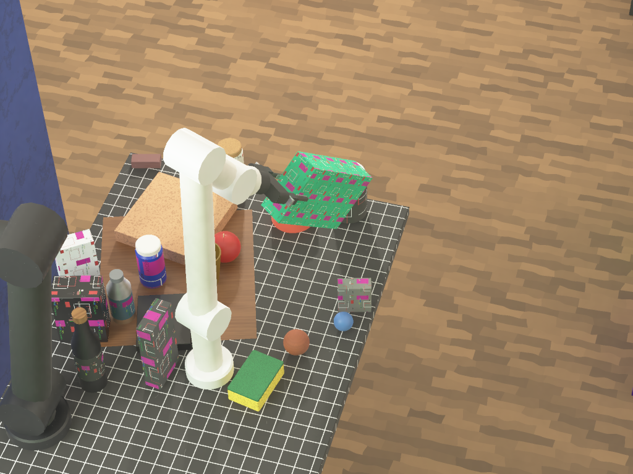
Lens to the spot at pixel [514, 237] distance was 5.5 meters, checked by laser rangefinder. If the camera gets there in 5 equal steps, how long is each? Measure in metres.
1.1 meters
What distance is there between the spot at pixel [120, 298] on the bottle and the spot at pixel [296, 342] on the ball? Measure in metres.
0.5 meters
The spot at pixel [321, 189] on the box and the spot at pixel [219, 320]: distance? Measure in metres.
0.46 meters
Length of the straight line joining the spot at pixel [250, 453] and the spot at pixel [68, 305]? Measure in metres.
0.65 meters
